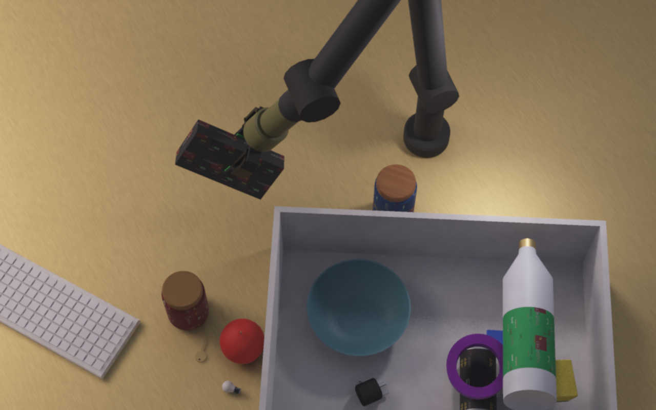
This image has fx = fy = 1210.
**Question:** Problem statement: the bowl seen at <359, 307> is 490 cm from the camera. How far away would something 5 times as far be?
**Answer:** 2450 cm

